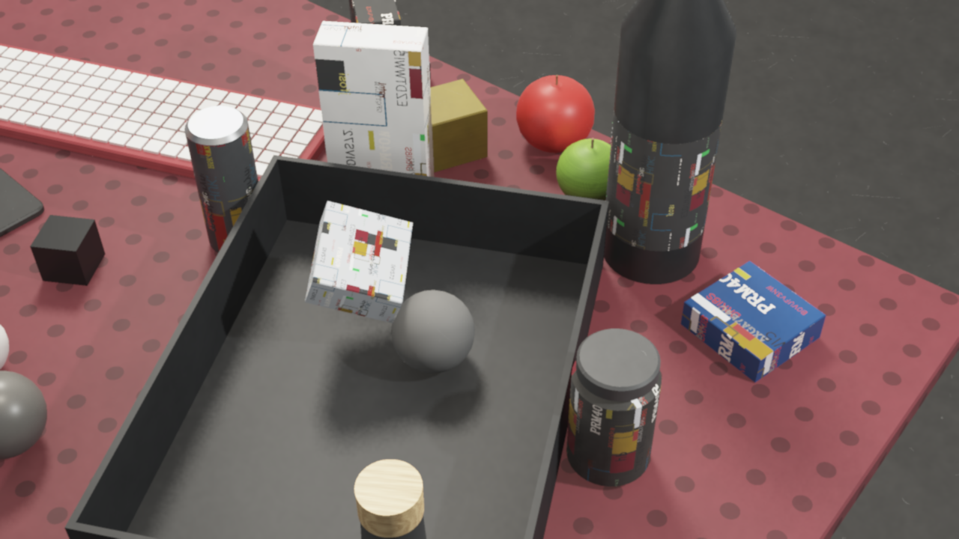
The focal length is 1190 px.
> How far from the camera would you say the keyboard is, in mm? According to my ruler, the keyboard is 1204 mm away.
1204 mm
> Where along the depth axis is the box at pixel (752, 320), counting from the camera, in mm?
973 mm
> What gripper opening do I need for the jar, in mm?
61 mm
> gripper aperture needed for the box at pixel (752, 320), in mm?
89 mm
